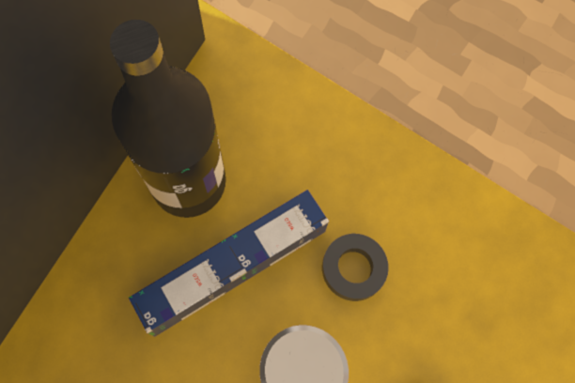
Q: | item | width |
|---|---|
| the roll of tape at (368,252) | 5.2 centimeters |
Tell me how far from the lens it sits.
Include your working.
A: Physical size ~ 5.2 cm, as given
Opposite edges: (322, 267), (388, 267)
Size in the image = 388 - 322 = 66 px
Focal length ~ 720 px
Distance from the camera = focal length * physical size / size in the image = 720 * 5.2 / 66 = 56.7 cm
